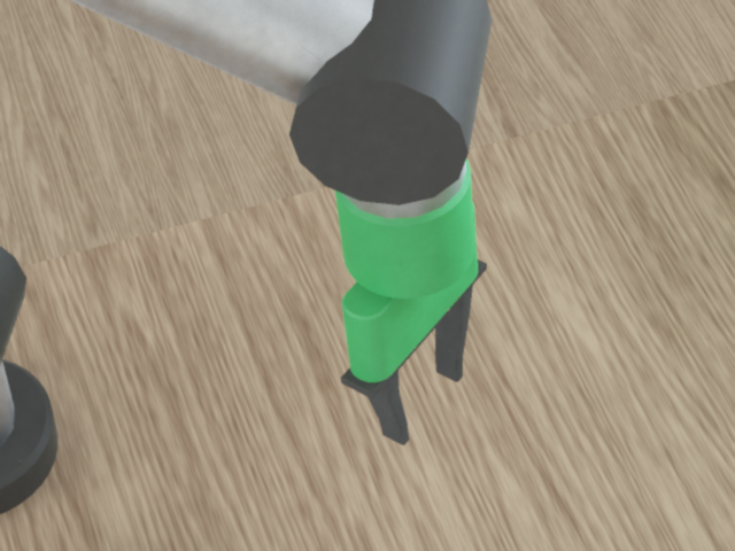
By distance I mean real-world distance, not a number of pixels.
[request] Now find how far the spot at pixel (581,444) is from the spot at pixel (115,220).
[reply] 122 centimeters
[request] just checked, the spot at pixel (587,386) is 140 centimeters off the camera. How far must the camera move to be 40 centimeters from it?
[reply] 100 centimeters
